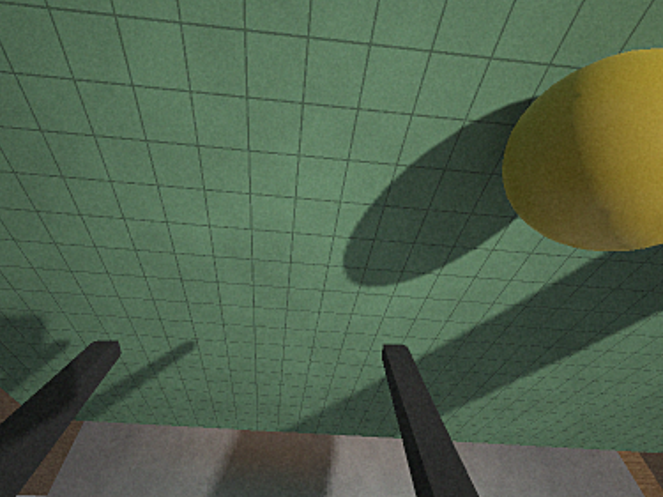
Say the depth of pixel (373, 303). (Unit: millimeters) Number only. 228
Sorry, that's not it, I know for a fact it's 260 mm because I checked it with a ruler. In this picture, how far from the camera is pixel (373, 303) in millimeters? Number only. 260
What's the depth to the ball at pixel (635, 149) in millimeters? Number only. 110
